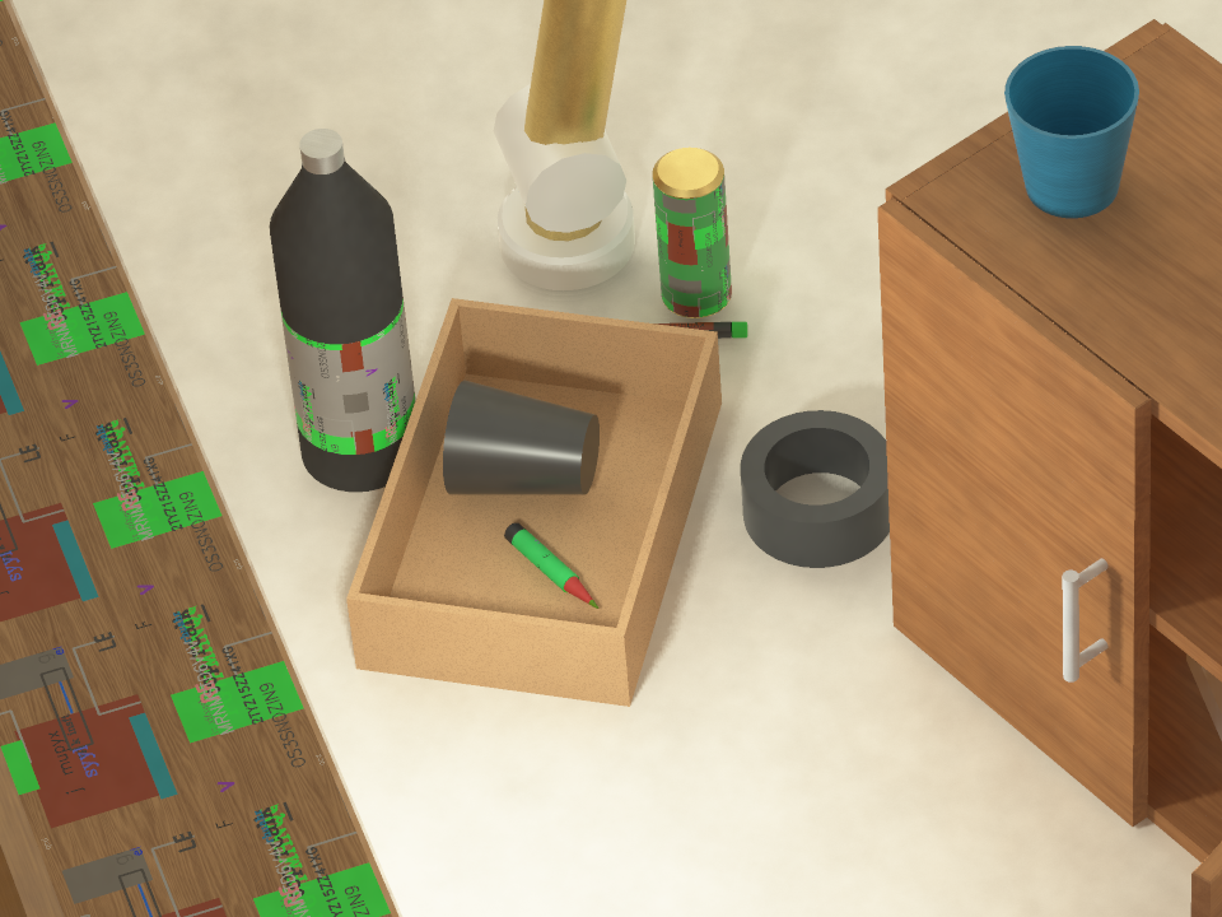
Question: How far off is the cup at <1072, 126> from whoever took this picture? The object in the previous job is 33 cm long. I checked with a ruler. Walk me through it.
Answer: Actual size ≈ 11.1 cm
Edges: (1061, 47), (1099, 212)
Apparent size = √((1099 − 1061)² + (212 − 47)²) = 169 px
Focal length ≈ 6040 px
Depth = focal length × actual size ÷ apparent size = 6040 × 11.1 ÷ 169 = 396.7 cm
